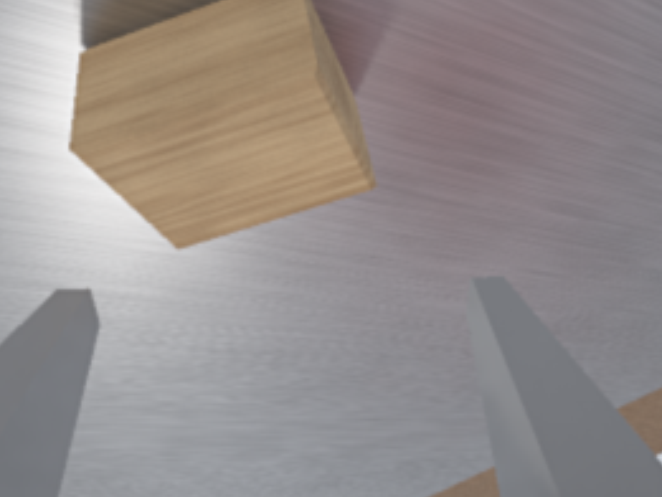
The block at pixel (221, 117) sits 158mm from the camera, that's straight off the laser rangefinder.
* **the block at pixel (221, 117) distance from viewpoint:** 158mm
